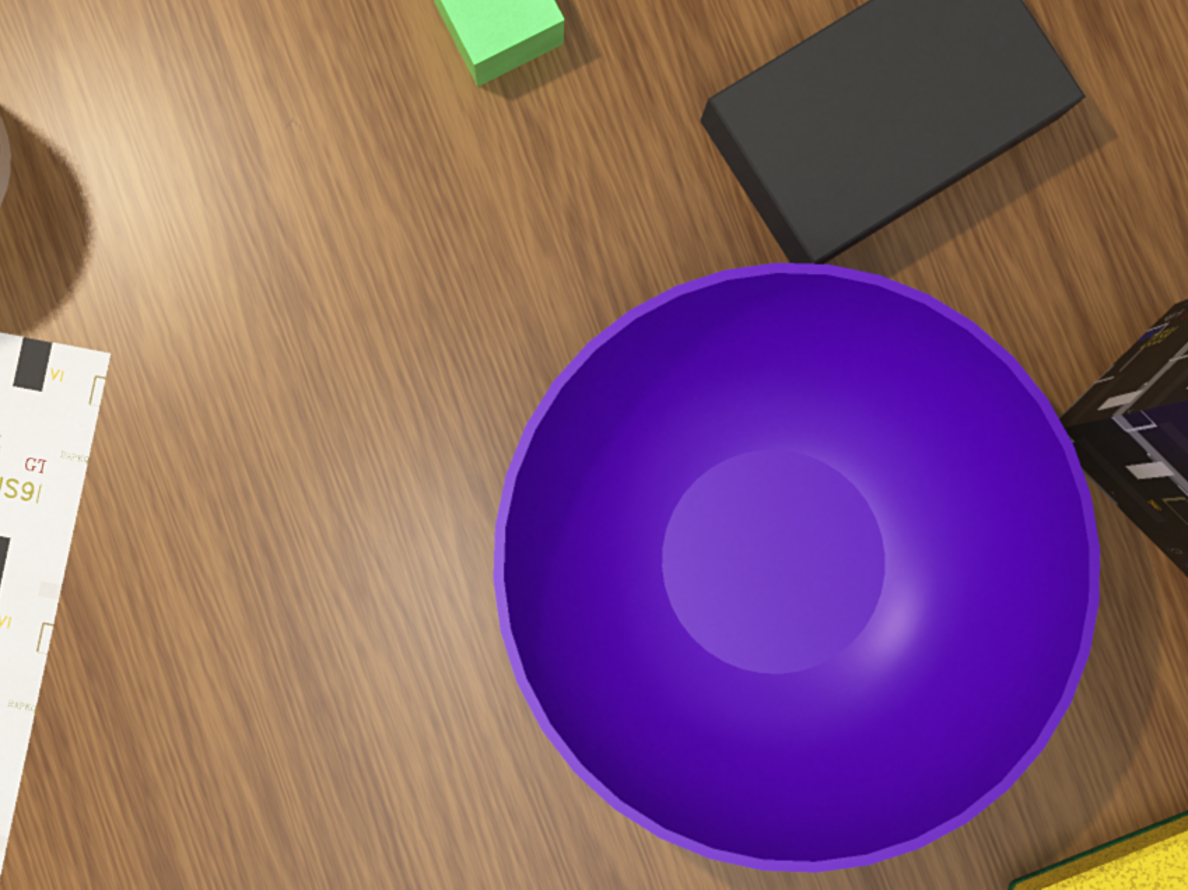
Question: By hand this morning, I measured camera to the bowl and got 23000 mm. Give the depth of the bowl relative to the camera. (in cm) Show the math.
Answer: 23000 mm can't be right, so I'll go by the picture.
Physical span ~ 17.6 cm
Opposite edges: (494, 567), (1099, 567)
Apparent span = 1099 - 494 = 605 px
Focal length ~ 2060 px
Depth = focal length * physical span / apparent span = 2060 * 17.6 / 605 = 59.9 cm
